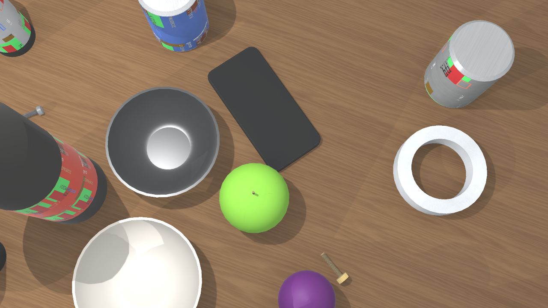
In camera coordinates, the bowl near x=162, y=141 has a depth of 695 millimeters.
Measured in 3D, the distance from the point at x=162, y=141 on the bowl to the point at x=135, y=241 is 129 millimeters.
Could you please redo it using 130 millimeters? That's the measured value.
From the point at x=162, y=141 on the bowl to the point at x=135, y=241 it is 130 millimeters.
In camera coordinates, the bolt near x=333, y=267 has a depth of 665 millimeters.
